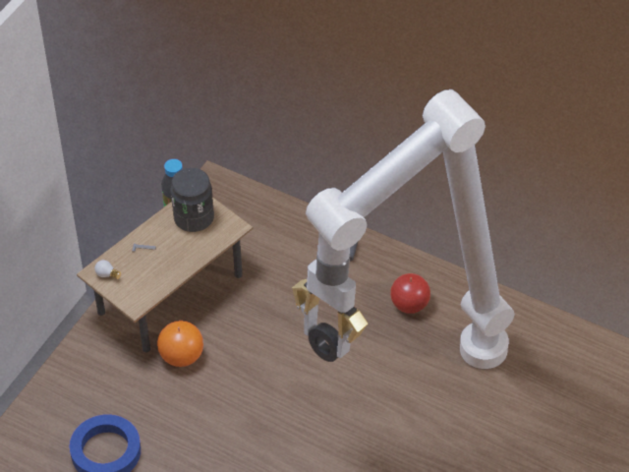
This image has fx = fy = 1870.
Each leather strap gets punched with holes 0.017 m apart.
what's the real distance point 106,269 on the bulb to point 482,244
0.65 m

